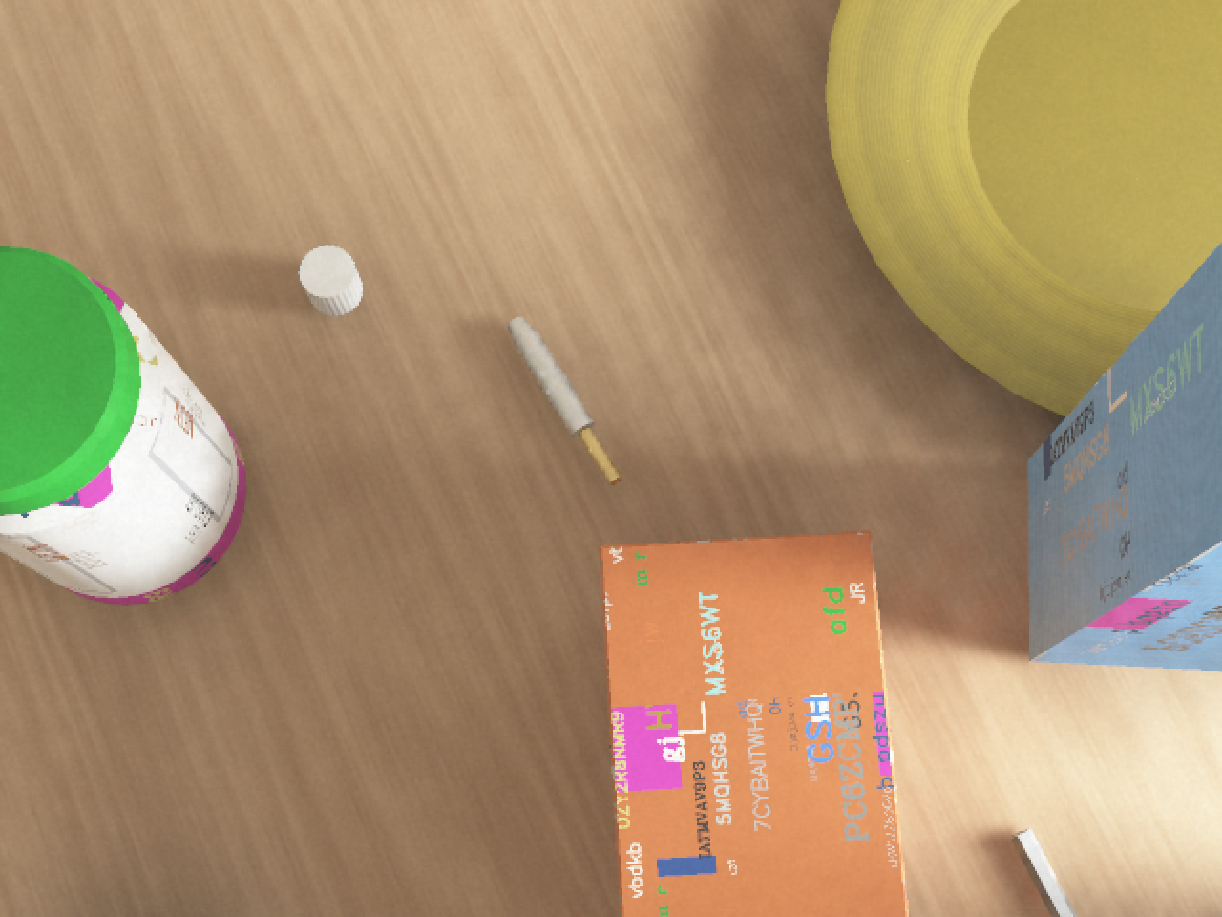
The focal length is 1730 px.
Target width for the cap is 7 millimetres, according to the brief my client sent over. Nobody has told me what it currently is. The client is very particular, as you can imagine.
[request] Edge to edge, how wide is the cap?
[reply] 15 millimetres
